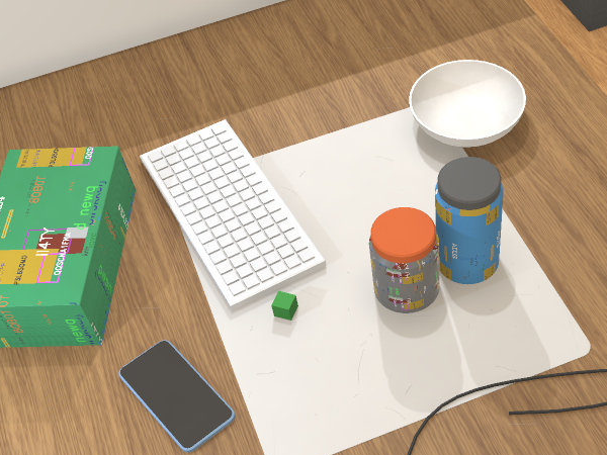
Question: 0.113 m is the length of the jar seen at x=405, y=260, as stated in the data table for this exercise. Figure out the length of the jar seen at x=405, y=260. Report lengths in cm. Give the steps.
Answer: Real size ≈ 11.3 cm, as given
No estimate is needed, so the answer is 11.3 cm.
